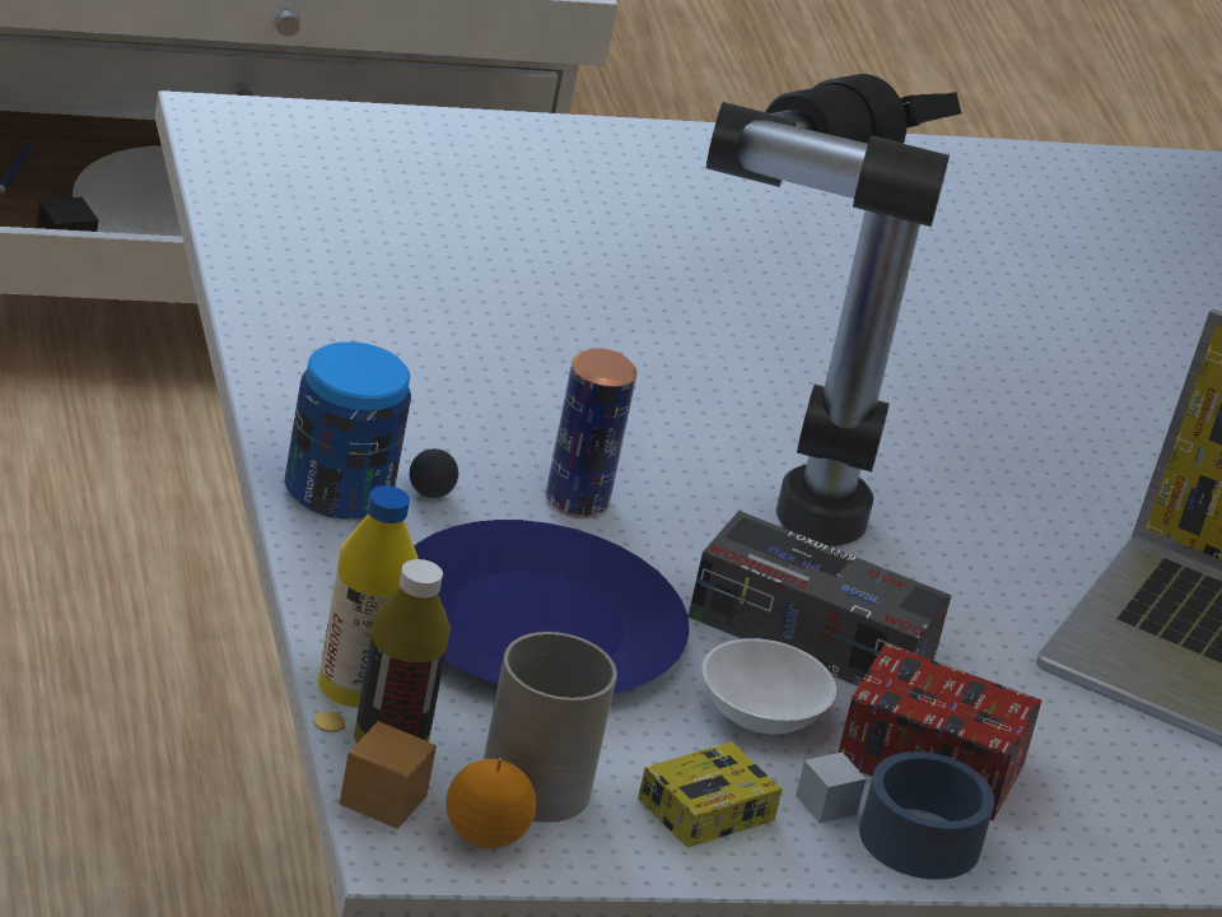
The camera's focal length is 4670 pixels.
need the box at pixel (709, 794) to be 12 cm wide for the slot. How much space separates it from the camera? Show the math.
Real size ≈ 9.2 cm
Opposite edges: (651, 811), (768, 775)
Size in the image = sqrt((768 - 651)^2 + (811 - 775)^2) = 122 px
Depth = focal length * real size / size in the image = 4670 * 9.2 / 122 = 352.2 cm
